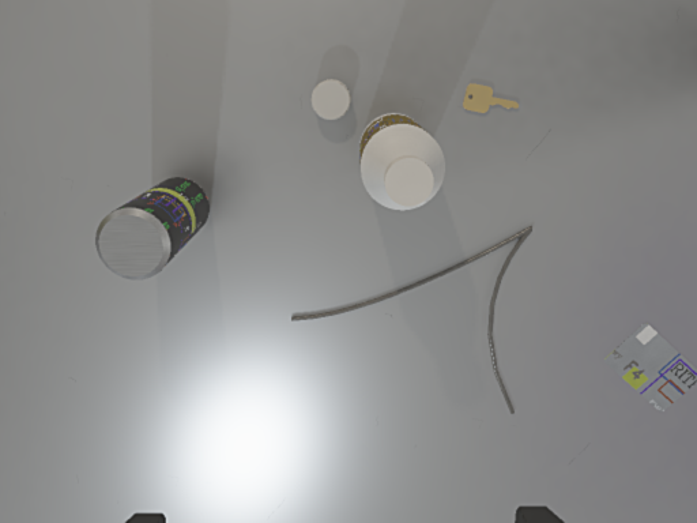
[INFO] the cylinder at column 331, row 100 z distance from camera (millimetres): 518
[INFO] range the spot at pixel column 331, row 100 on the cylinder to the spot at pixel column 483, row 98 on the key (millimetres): 130
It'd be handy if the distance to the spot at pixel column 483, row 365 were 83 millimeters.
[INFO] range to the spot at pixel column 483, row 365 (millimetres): 614
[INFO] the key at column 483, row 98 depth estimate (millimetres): 536
